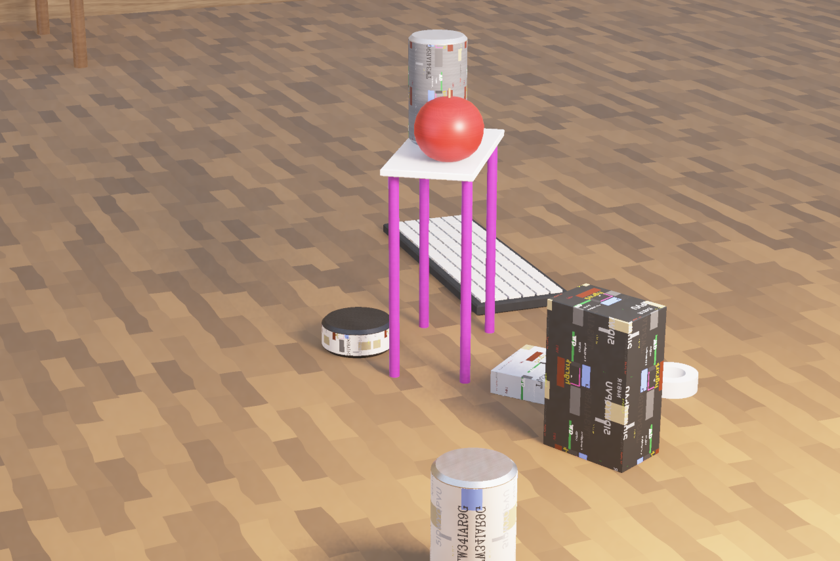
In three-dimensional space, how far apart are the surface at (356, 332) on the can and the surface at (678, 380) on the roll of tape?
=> 0.37 m.
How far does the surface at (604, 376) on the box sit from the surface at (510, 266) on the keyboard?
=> 0.57 m.
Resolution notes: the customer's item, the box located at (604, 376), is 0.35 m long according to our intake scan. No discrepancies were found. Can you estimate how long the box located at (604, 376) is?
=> 0.35 m.
